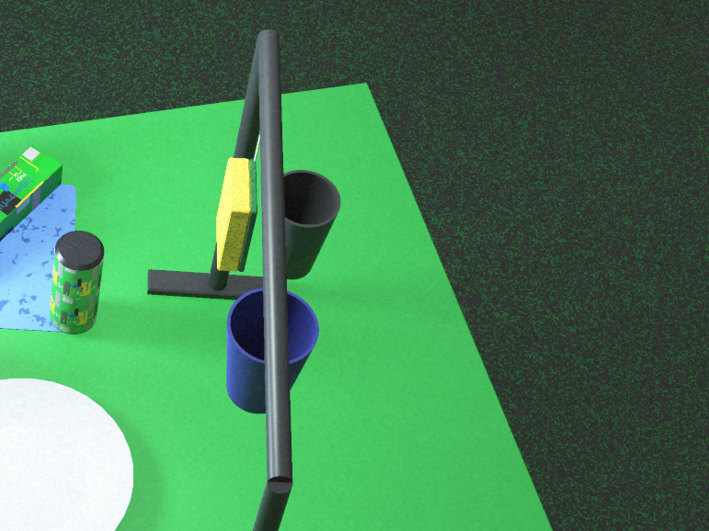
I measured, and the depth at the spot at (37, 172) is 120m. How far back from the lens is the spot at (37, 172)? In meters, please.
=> That 120m doesn't fit this picture. I'd estimate 2.17m.
